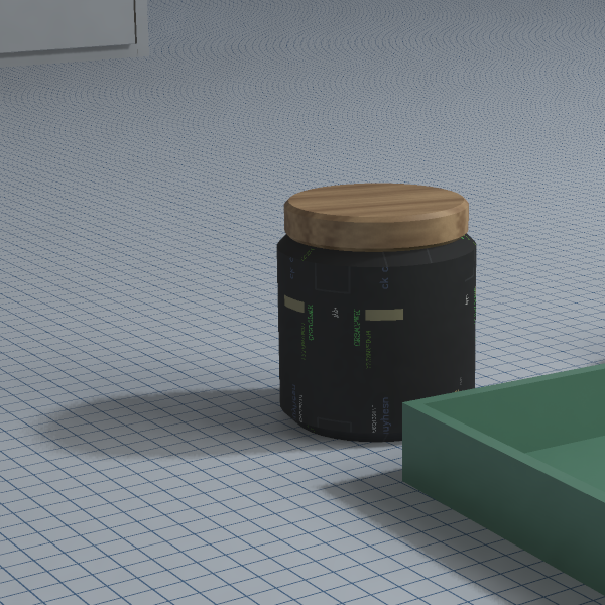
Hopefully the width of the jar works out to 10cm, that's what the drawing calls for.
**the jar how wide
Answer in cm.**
8.5 centimetres

